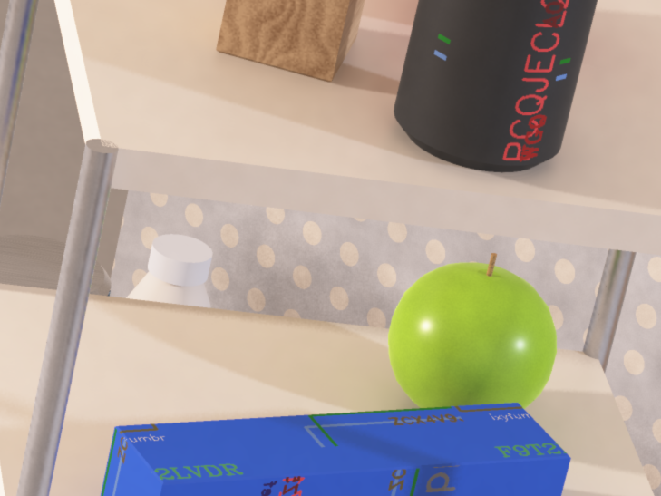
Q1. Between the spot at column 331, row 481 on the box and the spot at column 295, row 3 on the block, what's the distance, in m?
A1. 0.2 m

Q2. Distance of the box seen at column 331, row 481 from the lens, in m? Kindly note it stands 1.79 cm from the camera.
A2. I think there's been a mix-up: it looks like 1.79 m, not 1.79 cm.

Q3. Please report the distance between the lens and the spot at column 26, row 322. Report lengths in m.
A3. 1.93 m

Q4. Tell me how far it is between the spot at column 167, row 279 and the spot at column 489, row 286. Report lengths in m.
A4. 0.3 m

